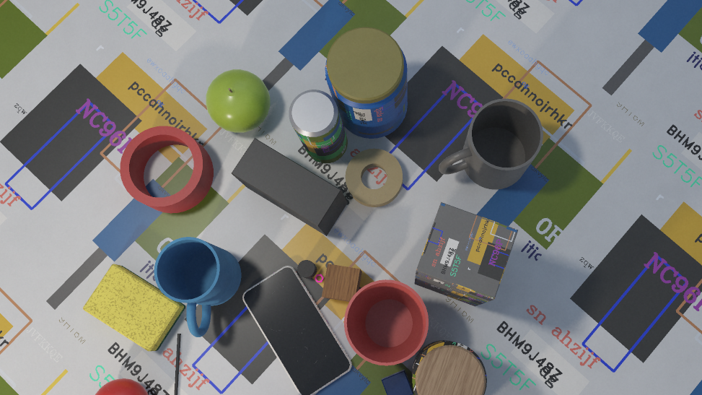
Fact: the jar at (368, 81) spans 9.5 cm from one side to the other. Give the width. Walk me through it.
Real size = 9.5 cm (your figure)
There's nothing to calculate: the width is 9.5 cm.
